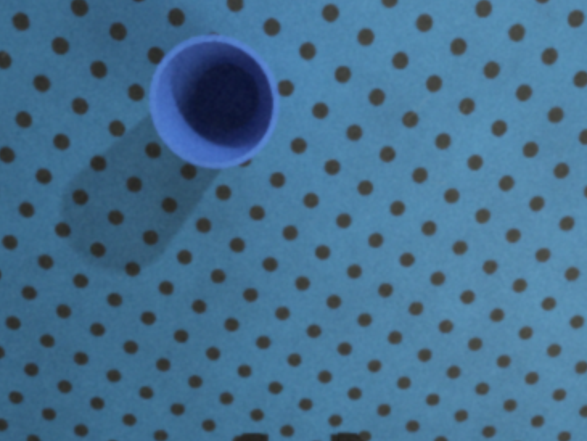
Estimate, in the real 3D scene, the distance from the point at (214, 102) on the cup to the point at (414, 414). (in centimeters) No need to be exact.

Roughly 26 centimetres

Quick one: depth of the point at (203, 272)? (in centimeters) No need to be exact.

Roughly 43 centimetres

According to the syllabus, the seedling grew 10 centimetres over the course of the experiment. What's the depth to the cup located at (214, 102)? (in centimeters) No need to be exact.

Roughly 41 centimetres

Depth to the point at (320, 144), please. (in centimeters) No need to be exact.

Roughly 42 centimetres

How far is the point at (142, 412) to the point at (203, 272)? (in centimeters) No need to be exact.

Roughly 12 centimetres

